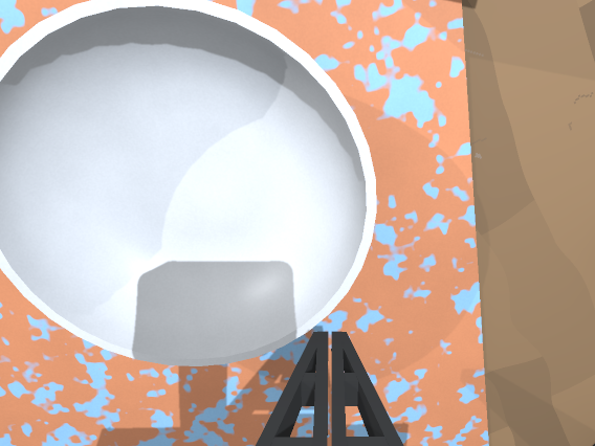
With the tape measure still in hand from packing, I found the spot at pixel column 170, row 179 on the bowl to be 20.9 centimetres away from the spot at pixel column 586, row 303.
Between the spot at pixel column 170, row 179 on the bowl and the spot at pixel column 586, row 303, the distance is 20.9 centimetres.
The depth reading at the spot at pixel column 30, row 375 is 25.8 centimetres.
